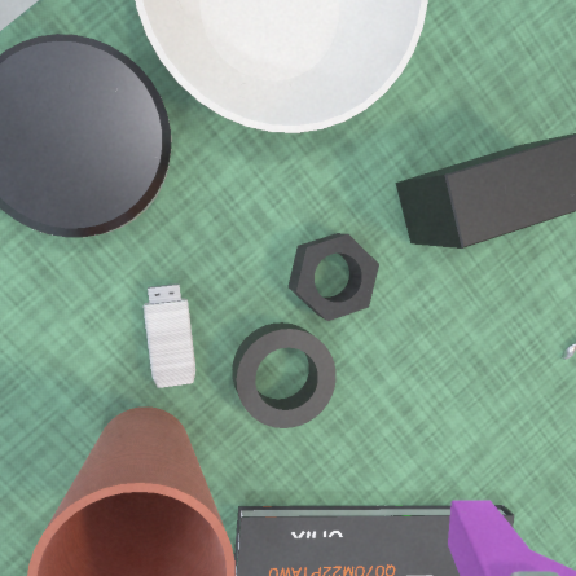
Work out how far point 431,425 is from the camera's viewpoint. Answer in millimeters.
337 mm
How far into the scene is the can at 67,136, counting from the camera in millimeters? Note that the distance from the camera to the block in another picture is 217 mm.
247 mm
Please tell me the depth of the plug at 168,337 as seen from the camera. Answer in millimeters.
289 mm
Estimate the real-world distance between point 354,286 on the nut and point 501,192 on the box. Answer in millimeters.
83 mm
